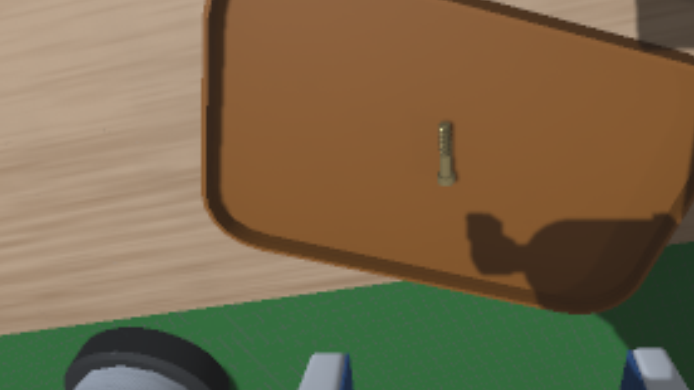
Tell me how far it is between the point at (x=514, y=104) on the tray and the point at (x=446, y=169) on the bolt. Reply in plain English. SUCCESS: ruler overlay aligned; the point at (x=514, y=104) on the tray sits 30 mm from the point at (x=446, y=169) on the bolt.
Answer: 30 mm, going by the figure you gave.
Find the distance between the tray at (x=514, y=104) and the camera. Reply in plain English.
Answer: 174 mm.
